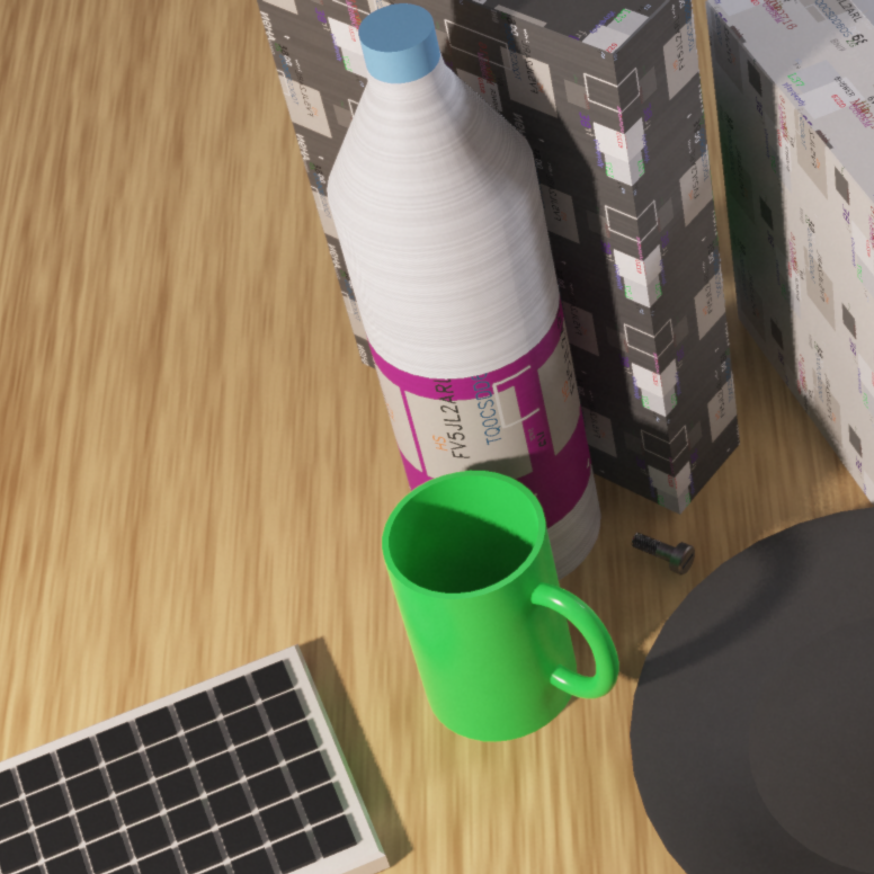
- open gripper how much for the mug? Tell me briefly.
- Around 2.9 inches across.
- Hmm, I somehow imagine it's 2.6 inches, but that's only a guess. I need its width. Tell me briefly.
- 2.9 inches or so.
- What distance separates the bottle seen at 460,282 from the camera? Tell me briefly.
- Maybe 37.4 inches.
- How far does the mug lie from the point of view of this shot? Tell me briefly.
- Roughly 39.2 inches.
